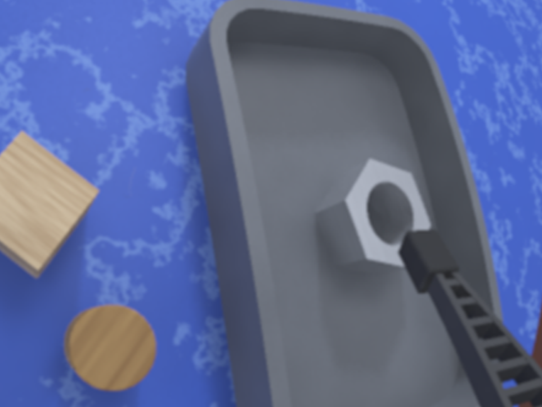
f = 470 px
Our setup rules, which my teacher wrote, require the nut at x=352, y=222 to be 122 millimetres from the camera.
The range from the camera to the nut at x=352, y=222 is 168 millimetres.
